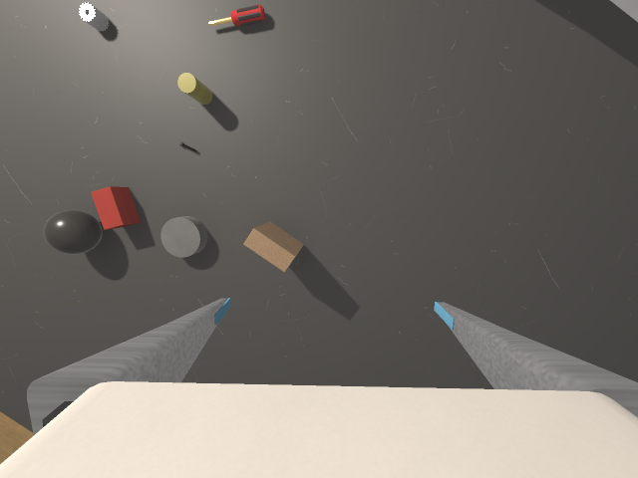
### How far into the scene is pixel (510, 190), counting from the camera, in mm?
About 412 mm.

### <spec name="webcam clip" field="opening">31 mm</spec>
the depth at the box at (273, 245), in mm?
About 353 mm.

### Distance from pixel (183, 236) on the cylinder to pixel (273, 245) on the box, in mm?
About 164 mm.

